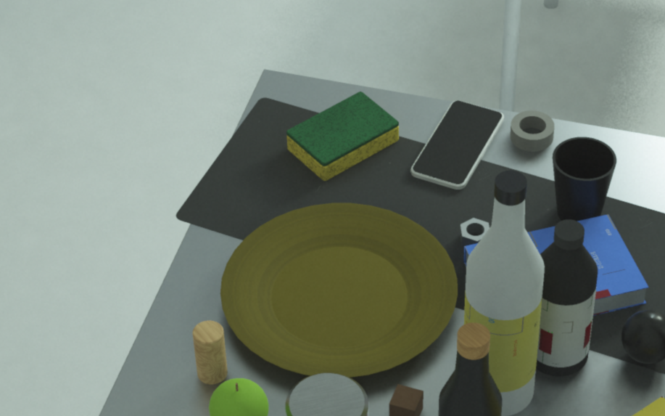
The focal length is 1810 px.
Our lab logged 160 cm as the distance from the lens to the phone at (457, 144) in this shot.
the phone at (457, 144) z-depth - 160 cm
